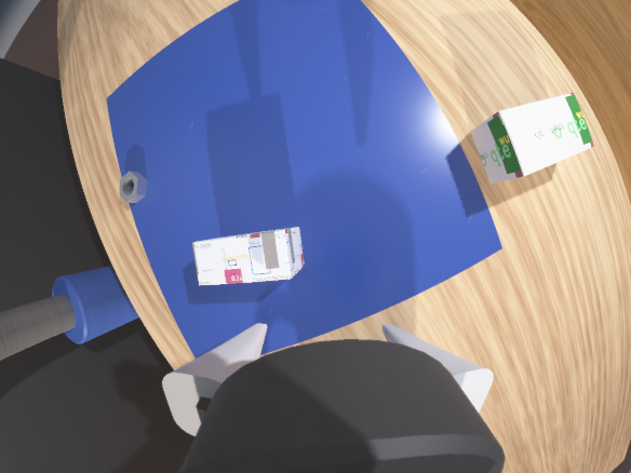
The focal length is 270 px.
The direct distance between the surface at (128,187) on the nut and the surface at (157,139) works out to 2.1 in.
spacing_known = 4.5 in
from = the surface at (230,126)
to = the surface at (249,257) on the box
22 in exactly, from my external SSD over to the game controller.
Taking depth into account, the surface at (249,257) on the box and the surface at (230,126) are 4.5 in apart.
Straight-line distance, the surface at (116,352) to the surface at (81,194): 18.3 in.
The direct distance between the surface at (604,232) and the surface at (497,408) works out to 8.1 in.
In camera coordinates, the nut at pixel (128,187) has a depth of 8.3 in.
